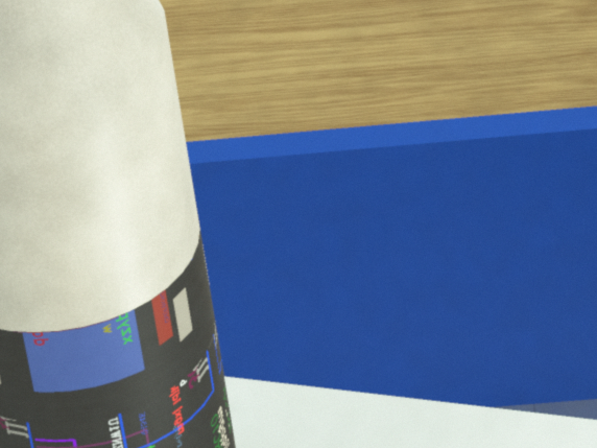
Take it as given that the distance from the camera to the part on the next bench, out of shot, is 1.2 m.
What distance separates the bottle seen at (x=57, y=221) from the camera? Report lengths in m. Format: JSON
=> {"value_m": 1.156}
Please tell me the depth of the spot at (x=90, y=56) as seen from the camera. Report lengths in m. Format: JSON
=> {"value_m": 1.137}
